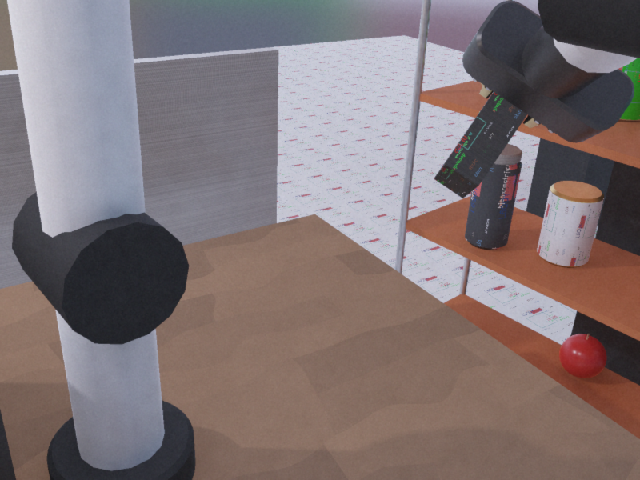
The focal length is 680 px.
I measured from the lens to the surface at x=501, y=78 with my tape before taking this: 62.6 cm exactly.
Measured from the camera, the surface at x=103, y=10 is 40.1 cm away.
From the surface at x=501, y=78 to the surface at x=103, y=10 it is 37.1 cm.
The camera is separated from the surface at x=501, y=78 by 62.6 cm.
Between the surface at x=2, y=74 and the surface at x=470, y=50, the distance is 62.3 cm.
